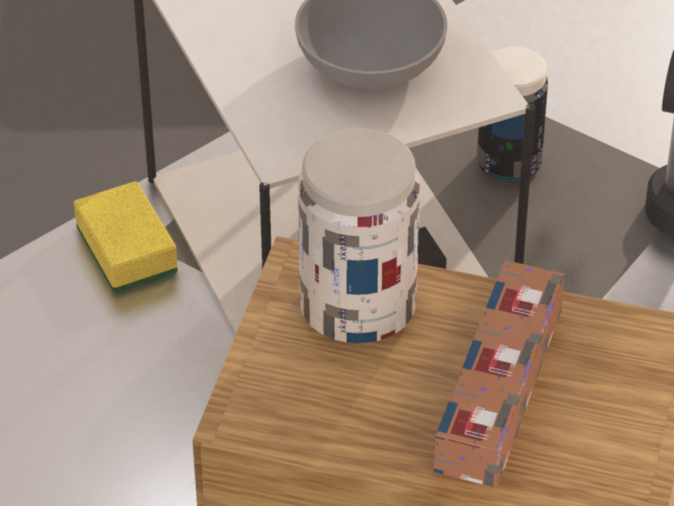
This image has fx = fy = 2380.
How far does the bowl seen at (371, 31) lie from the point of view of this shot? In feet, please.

6.6ft.

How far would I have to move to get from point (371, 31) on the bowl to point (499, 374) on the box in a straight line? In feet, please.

1.5ft.

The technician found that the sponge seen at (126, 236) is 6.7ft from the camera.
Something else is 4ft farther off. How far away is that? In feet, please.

10.7ft.

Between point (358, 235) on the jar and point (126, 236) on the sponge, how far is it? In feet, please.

1.7ft.

